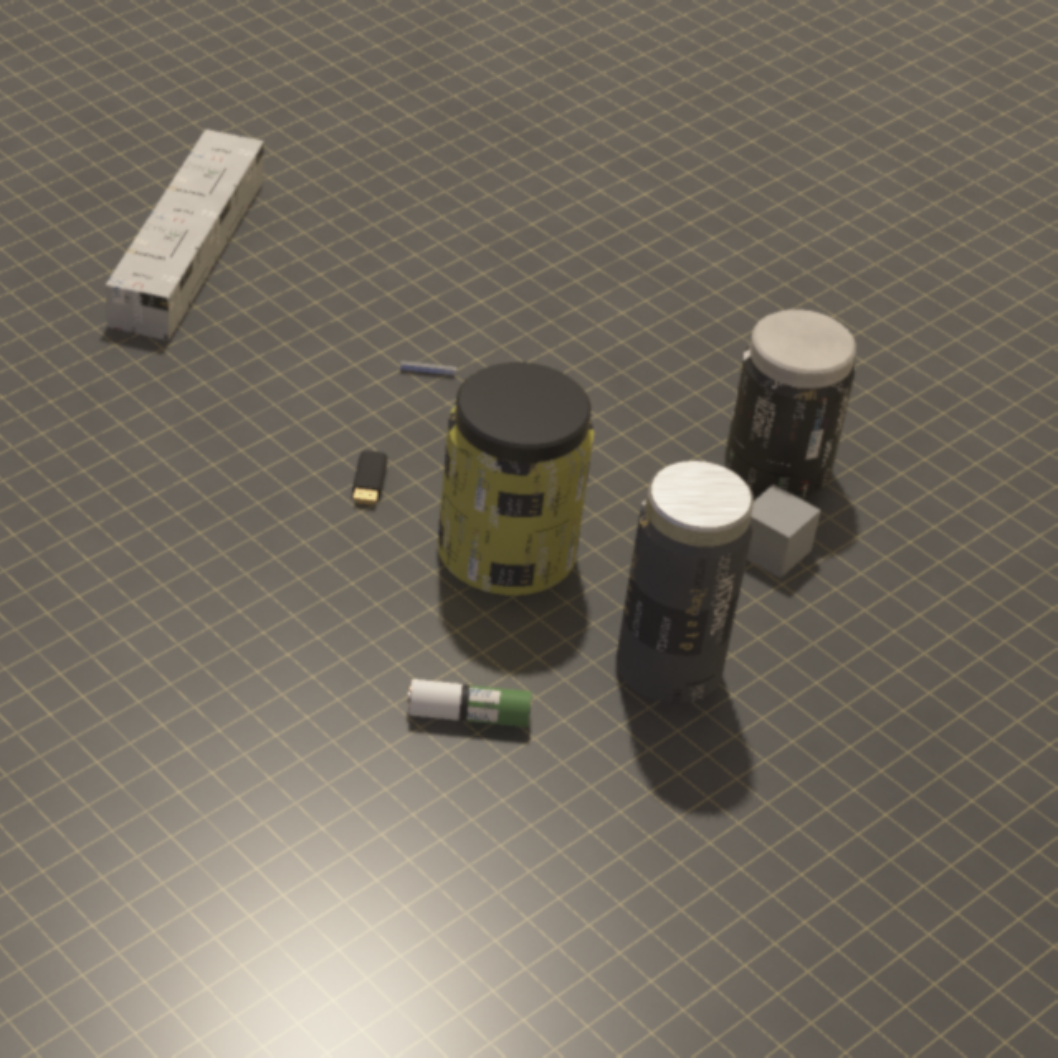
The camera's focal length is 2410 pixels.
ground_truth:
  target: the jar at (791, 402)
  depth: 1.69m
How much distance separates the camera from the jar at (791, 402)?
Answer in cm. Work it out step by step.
Distance from the camera ≈ 169.0 cm, as given
There's nothing to calculate: the depth is 169.0 cm.
